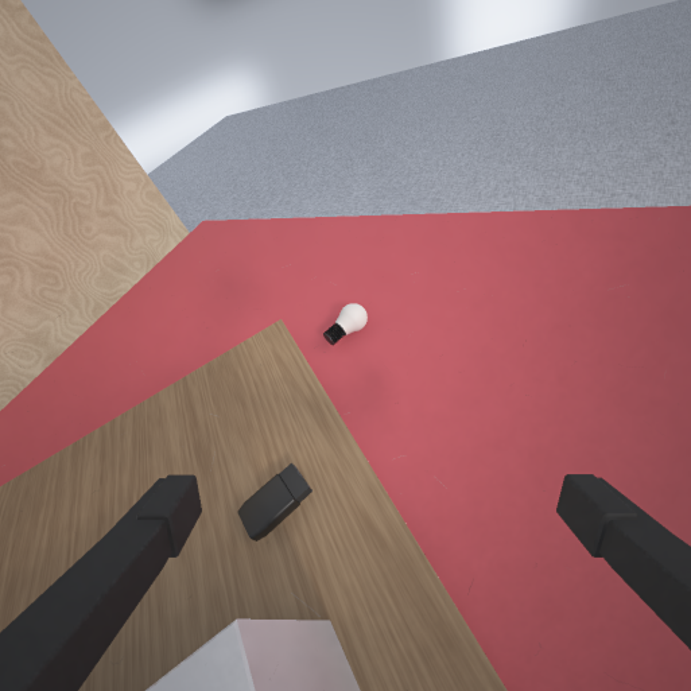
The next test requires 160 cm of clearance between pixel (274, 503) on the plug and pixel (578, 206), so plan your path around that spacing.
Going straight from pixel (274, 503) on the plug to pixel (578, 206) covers 179.4 cm.
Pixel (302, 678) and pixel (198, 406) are 21.4 cm apart.
